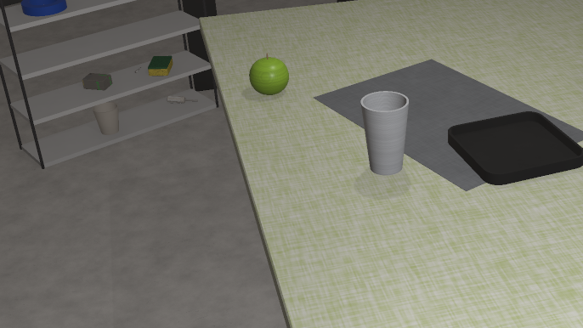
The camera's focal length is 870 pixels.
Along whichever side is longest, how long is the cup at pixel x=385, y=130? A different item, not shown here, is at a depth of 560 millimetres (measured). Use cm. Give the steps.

Depth: about 121.7 cm
Opposite edges: (384, 91), (384, 174)
Apparent size = 174 - 91 = 83 px
True size = depth * apparent size / focal length = 121.7 * 83 / 870 = 11.6 cm
